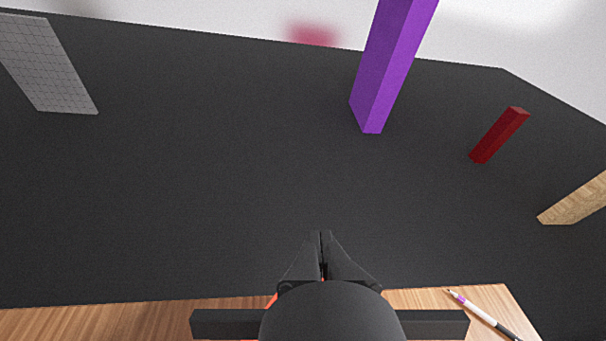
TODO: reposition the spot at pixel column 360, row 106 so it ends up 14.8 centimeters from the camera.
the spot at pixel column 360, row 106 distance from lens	225.7 centimeters
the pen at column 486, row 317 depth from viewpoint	25.9 centimeters
